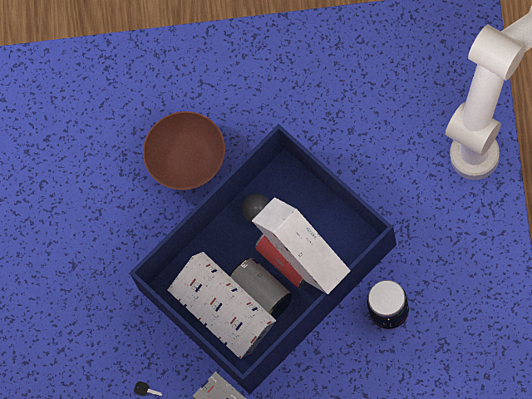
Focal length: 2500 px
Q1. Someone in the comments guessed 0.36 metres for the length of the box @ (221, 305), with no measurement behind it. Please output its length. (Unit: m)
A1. ~0.2 metres

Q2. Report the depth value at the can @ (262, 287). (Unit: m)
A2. ~4.69 metres

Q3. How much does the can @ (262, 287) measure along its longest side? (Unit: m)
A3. ~0.12 metres

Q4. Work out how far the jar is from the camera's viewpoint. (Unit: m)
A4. ~4.64 metres

